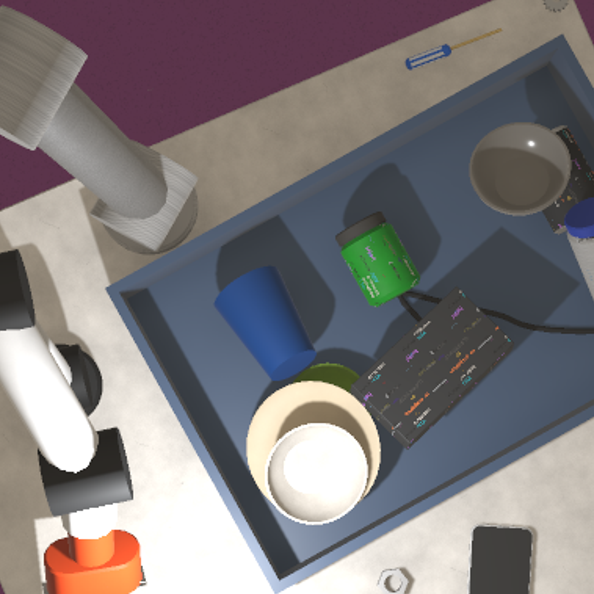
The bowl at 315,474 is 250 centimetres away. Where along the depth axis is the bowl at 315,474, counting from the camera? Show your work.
Depth ~ 250.0 cm, as given
No estimate is needed, so the answer is 250.0 cm.
